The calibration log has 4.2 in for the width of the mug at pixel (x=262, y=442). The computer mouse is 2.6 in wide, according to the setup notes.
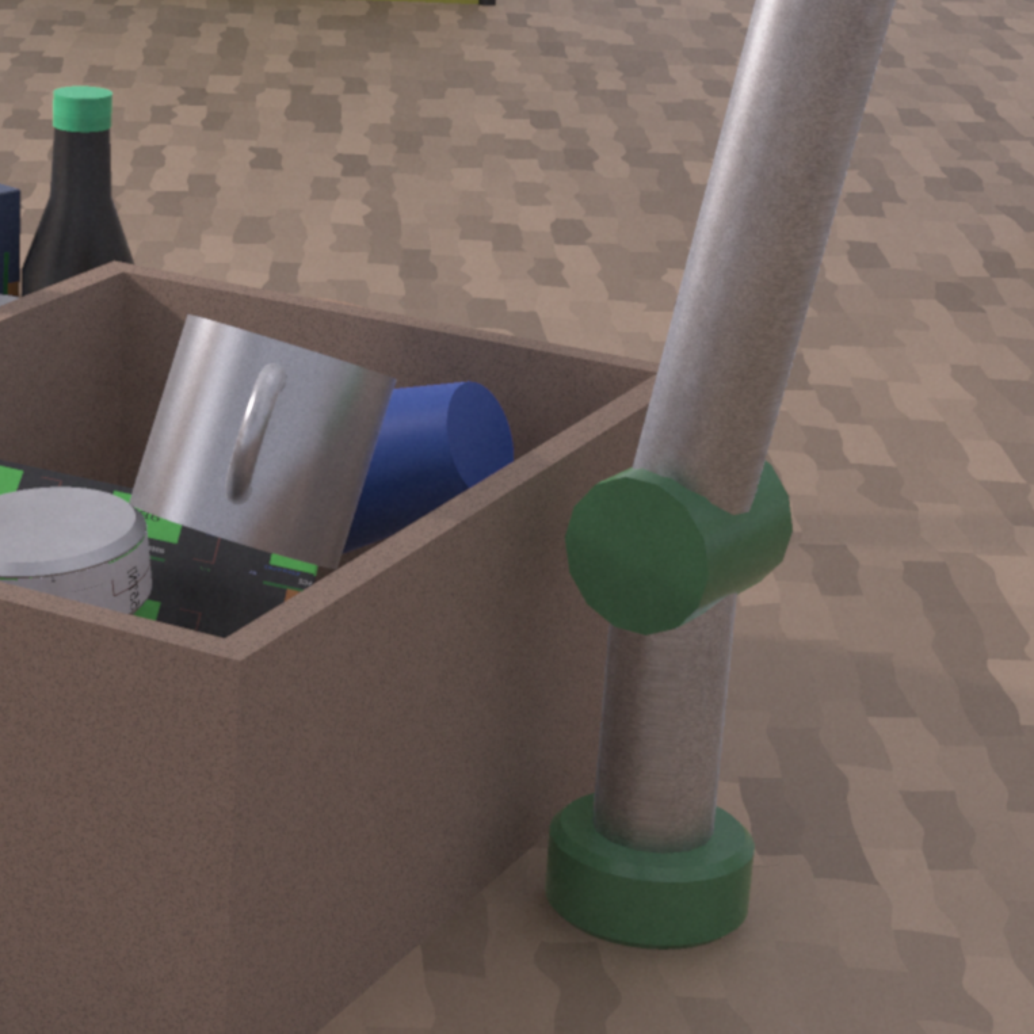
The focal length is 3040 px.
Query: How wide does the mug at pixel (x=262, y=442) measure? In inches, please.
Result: It's 4.2 in, as stated.
